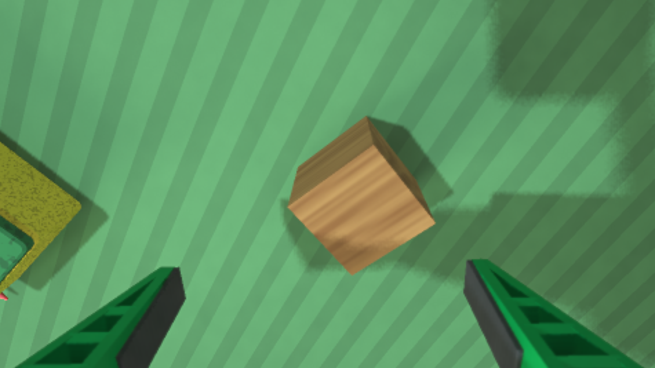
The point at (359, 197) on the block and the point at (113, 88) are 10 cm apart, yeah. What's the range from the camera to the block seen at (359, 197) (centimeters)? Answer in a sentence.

The camera is separated from the block seen at (359, 197) by 12.2 cm.

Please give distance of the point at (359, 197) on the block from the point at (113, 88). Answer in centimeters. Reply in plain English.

Straight-line distance, the point at (359, 197) on the block to the point at (113, 88): 10 cm.

